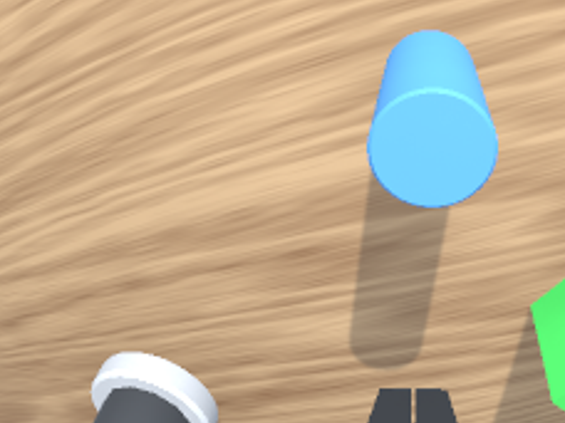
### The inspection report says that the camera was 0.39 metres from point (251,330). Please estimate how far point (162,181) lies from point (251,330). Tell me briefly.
I get 0.122 metres.

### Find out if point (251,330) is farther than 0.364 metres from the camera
yes

